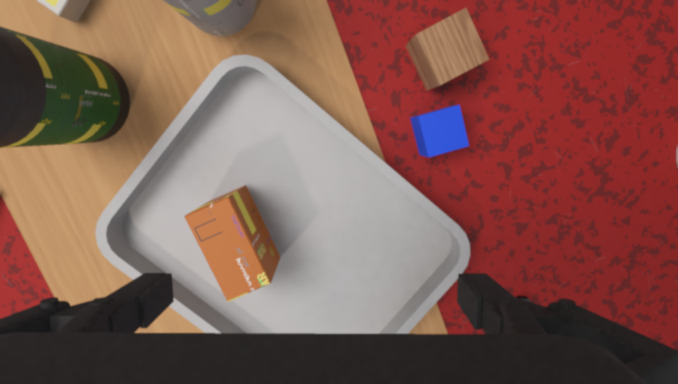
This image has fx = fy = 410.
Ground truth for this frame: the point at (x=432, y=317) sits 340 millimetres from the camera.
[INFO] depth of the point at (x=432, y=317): 340 millimetres
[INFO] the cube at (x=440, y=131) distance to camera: 289 millimetres
